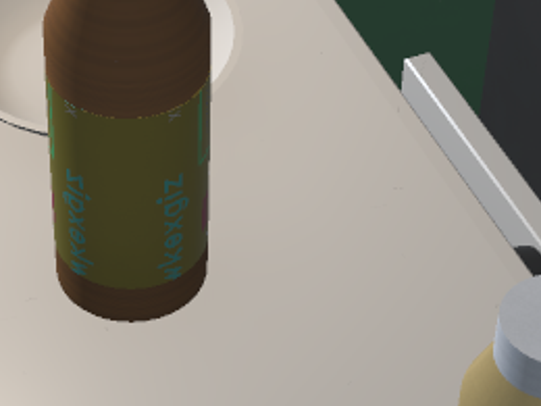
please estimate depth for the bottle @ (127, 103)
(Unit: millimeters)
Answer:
Around 598 millimeters.
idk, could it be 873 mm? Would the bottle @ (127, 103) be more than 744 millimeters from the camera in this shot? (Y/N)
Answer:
N
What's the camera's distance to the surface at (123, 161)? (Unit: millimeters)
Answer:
The surface at (123, 161) sits about 614 millimeters away.
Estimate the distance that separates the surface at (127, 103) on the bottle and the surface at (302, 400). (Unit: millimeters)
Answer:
108 millimeters
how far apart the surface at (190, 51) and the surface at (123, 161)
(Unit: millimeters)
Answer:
My estimate is 39 millimeters.
